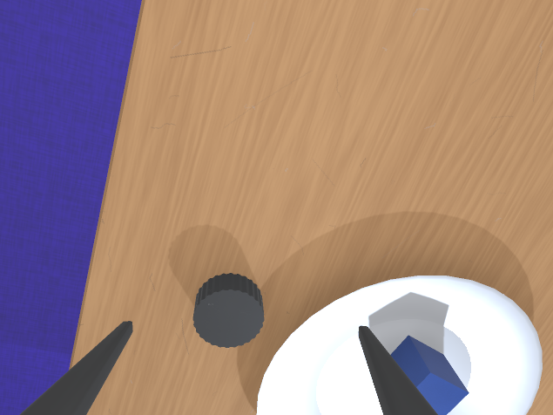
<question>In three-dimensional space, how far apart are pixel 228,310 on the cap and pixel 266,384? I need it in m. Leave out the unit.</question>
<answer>0.068</answer>
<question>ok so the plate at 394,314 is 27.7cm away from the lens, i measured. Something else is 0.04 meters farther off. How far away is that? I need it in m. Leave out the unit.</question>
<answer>0.317</answer>
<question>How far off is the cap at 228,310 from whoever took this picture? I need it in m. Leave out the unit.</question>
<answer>0.249</answer>
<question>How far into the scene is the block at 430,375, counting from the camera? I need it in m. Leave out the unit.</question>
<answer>0.257</answer>
